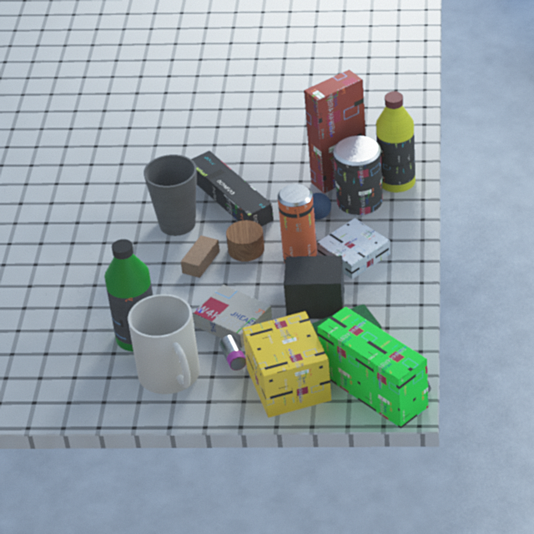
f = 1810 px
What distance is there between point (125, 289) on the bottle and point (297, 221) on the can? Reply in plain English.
Roughly 29 cm.
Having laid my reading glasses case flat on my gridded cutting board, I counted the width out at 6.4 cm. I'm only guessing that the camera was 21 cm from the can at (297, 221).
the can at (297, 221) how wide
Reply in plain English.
Probably around 5 cm.
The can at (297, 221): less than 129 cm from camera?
No
